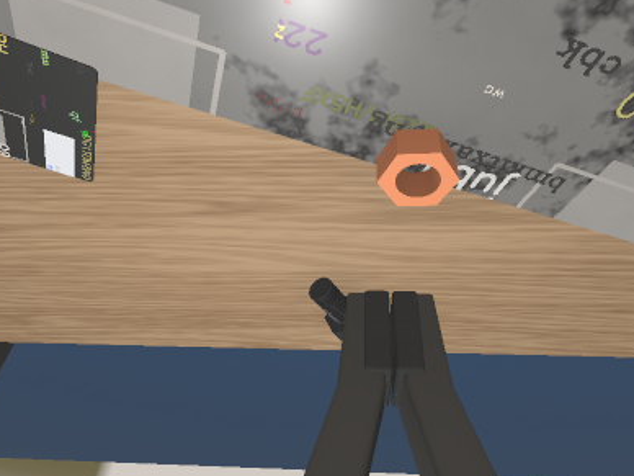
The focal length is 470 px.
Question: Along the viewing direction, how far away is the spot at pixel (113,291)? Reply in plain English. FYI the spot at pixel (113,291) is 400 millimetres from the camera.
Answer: The camera sees the spot at pixel (113,291) at a depth of 400 millimetres.

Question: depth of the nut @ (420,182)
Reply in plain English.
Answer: The camera depth at the nut @ (420,182) is 264 millimetres.

